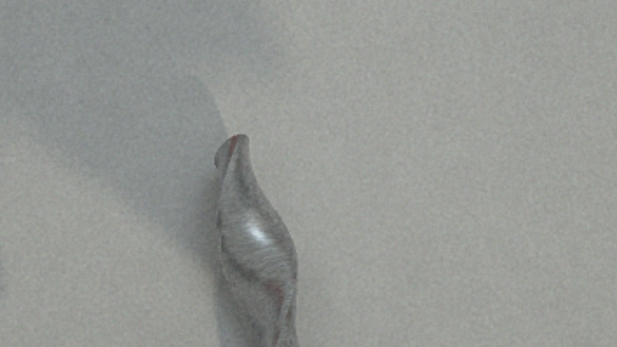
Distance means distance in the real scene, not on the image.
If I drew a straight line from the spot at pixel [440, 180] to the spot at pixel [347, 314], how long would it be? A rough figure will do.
Roughly 0.03 meters
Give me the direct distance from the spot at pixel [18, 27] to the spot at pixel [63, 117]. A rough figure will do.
Roughly 0.02 meters
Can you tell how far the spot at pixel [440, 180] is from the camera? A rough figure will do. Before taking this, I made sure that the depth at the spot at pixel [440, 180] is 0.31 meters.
0.31 meters
